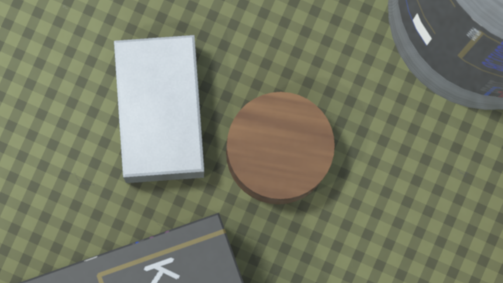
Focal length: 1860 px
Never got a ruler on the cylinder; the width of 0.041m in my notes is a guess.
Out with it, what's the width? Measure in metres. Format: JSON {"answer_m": 0.046}
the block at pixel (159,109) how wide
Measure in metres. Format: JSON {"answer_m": 0.033}
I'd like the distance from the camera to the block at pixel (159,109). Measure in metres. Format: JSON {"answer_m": 0.77}
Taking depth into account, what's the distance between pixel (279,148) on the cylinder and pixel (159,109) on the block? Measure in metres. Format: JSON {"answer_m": 0.052}
